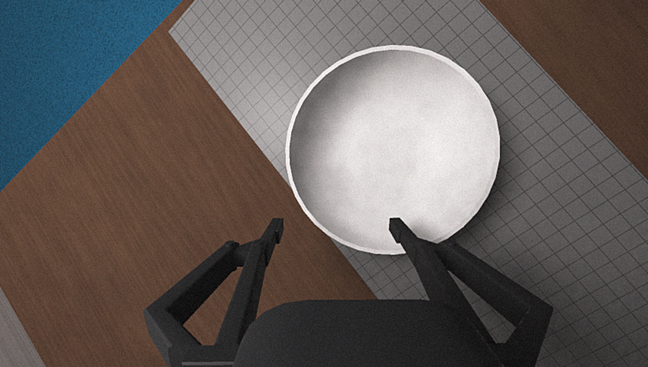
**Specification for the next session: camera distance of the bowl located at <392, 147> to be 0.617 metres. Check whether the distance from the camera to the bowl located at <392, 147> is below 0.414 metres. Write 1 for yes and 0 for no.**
1

